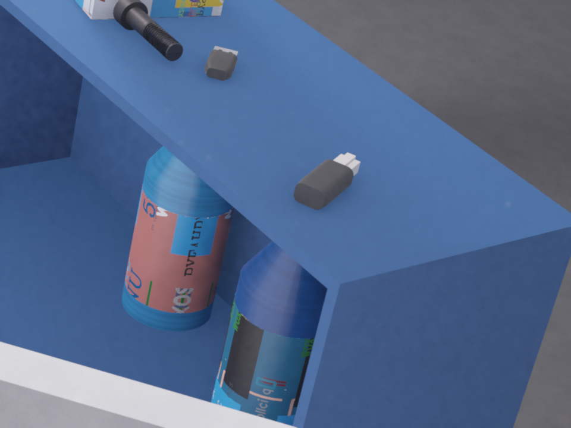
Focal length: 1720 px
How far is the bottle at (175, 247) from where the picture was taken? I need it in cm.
112.2 cm or so.
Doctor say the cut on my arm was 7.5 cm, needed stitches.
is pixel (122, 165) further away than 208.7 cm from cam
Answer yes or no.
No
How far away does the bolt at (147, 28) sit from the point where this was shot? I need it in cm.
Somewhere near 100.2 cm.
